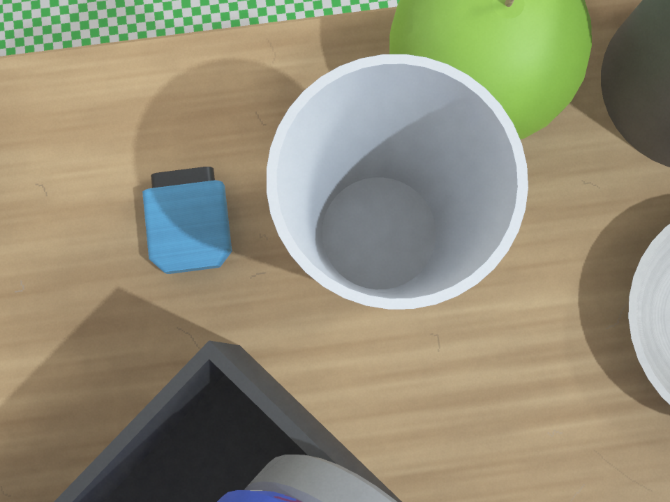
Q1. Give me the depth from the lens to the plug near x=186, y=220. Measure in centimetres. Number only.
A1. 30.2

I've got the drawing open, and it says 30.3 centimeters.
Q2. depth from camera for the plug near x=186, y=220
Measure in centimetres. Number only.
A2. 30.3

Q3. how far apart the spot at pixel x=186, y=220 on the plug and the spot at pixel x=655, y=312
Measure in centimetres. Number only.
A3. 19.3

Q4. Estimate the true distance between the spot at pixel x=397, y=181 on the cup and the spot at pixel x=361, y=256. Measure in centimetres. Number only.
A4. 3.5

